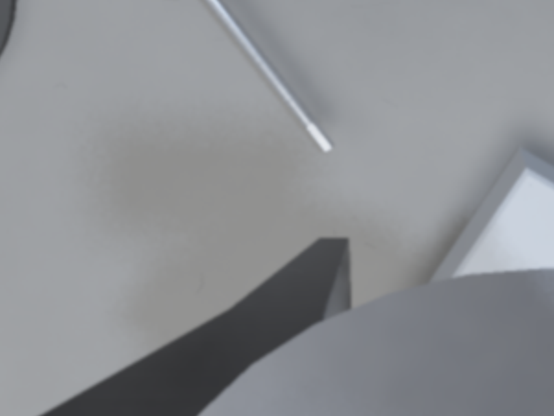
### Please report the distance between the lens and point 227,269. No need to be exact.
About 29 centimeters

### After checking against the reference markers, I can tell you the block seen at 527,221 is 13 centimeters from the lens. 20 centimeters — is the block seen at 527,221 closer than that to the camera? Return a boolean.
True

